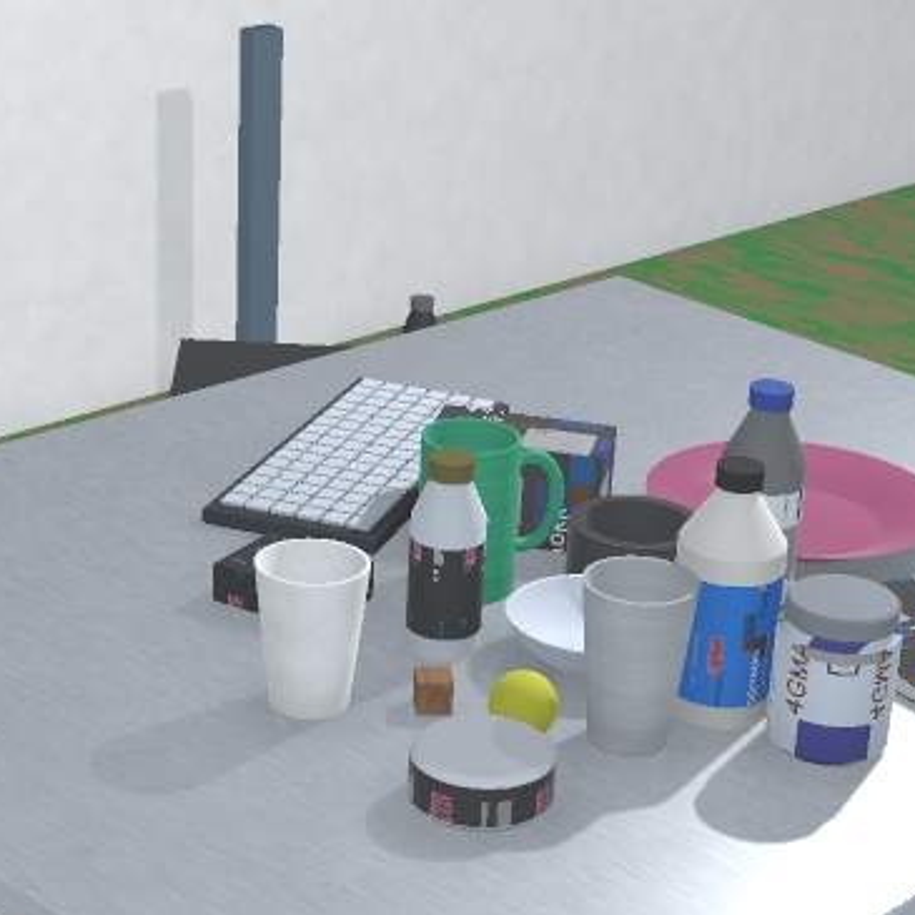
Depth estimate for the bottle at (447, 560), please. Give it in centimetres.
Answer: 156 cm
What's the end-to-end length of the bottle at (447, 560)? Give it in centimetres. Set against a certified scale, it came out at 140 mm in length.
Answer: 14 cm
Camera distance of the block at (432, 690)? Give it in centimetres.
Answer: 153 cm
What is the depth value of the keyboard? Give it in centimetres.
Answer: 185 cm
